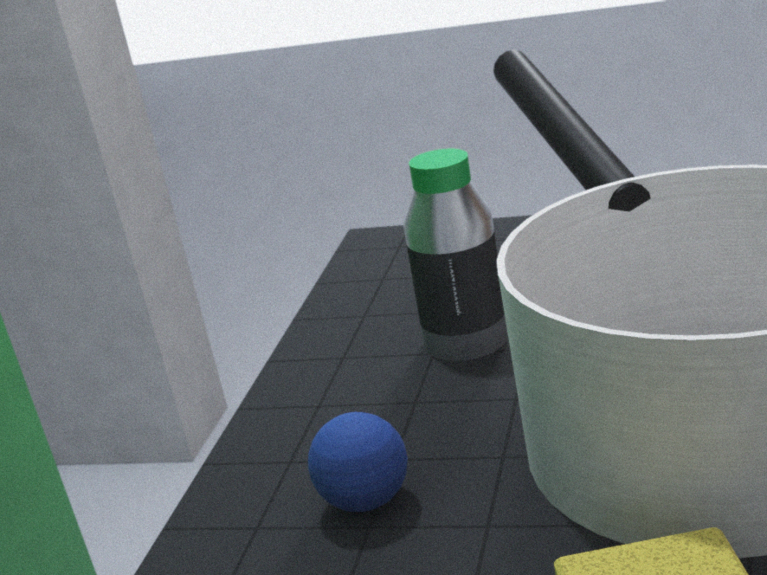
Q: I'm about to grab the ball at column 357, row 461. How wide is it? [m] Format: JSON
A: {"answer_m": 0.041}
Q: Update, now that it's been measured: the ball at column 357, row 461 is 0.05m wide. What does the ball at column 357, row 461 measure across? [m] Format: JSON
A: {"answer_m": 0.05}
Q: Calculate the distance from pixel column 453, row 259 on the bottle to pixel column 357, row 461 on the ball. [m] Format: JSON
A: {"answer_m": 0.18}
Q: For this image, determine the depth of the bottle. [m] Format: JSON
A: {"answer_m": 0.689}
